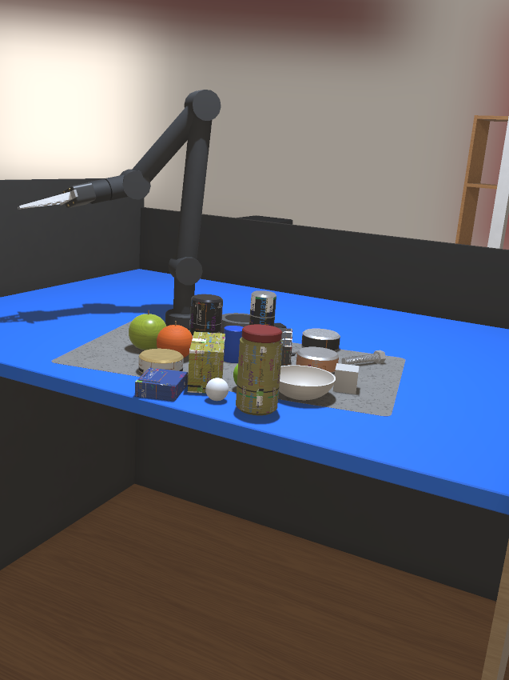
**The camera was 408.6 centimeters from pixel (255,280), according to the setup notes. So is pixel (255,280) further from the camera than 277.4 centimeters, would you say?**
Yes

